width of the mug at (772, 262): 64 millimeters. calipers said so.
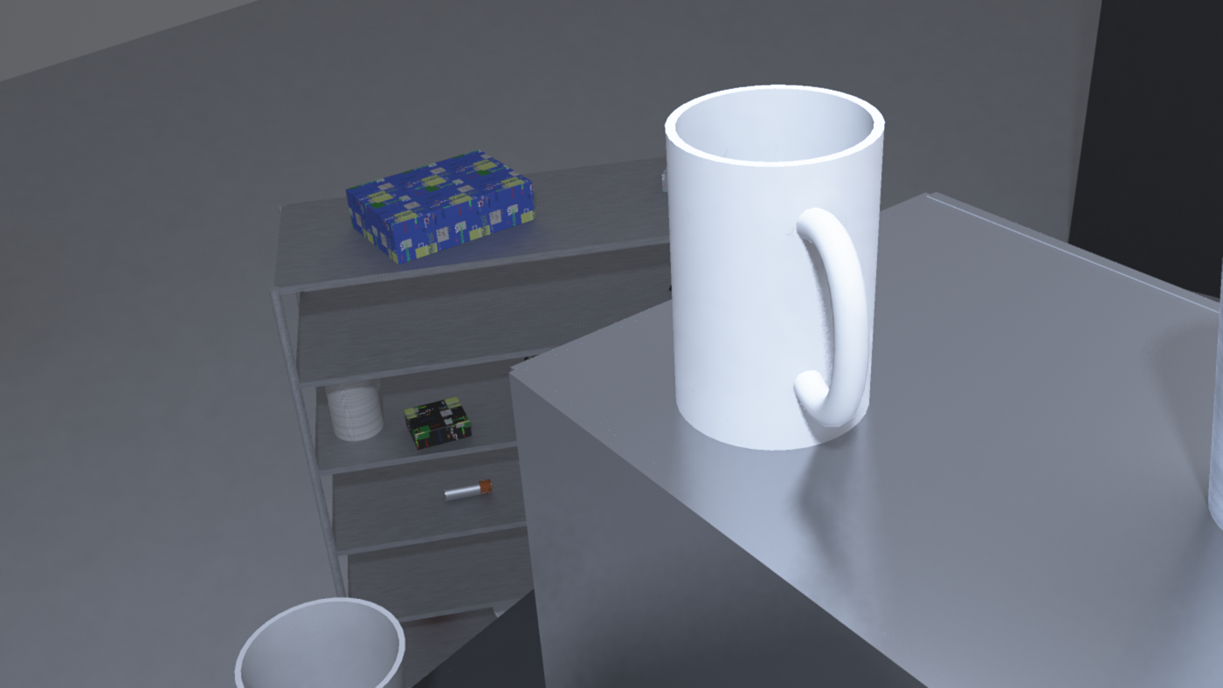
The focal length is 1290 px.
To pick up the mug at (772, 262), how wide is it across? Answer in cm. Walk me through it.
Actual size = 6.4 cm, as given
No estimate is needed, so the answer is 6.4 cm.
